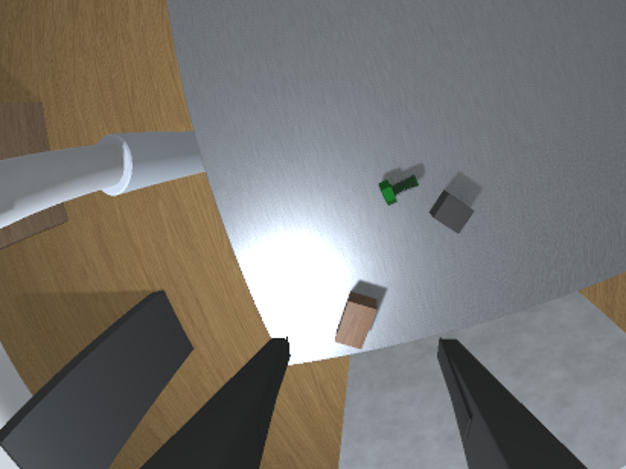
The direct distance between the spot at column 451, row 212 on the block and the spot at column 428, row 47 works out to 0.195 meters.
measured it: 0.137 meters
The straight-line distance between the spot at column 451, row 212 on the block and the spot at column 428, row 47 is 0.137 meters.
